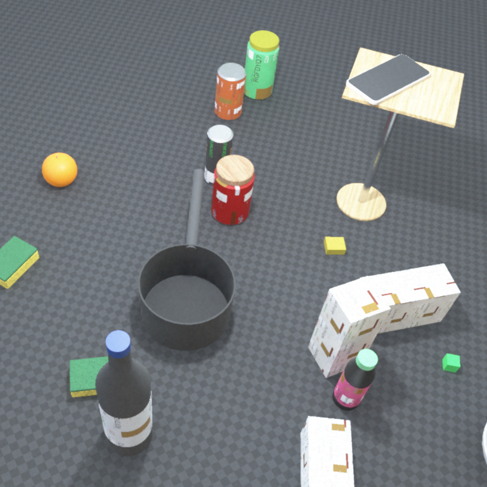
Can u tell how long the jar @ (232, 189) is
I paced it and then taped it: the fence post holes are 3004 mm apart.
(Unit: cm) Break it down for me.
Distance from the camera ≈ 123.6 cm
Endpoints: (229, 223), (236, 155)
Size in pixels = √((236 − 229)² + (223 − 155)²) = 68 px
Focal length ≈ 620 px
Actual size = distance from the camera × size in pixels / focal length = 123.6 × 68 / 620 = 13.6 cm
